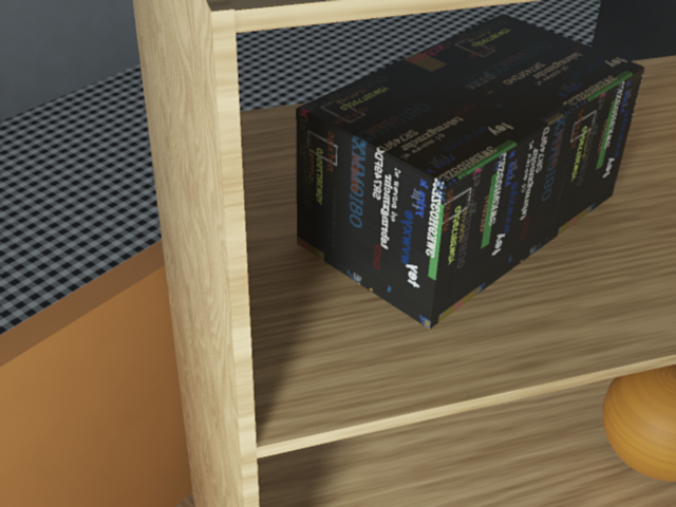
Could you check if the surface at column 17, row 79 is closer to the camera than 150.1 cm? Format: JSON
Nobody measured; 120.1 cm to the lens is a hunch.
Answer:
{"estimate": false}
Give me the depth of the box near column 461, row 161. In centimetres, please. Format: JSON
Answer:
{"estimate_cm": 31.4}
